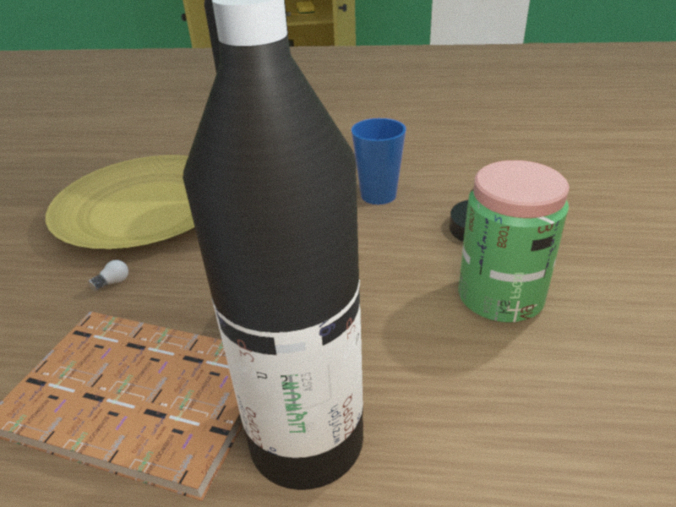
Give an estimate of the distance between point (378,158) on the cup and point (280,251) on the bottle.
Roughly 40.1 cm.

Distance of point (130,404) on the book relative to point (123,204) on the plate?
They're about 34.8 cm apart.

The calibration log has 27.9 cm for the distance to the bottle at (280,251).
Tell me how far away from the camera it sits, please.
27.9 cm from the camera.

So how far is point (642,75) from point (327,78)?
64.4 cm

